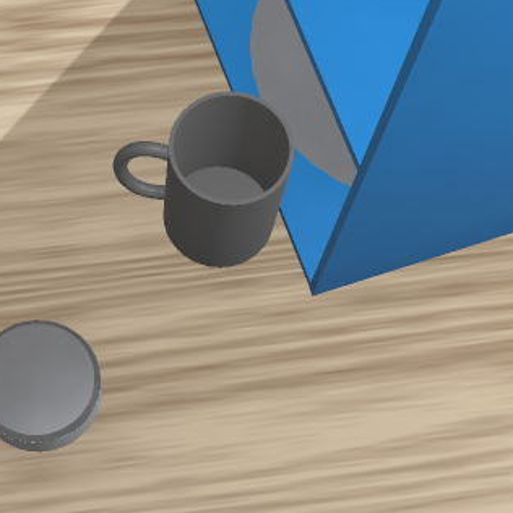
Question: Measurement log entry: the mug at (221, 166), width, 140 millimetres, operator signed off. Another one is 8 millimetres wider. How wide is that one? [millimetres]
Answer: 148 millimetres

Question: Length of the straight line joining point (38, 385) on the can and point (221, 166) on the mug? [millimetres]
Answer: 280 millimetres

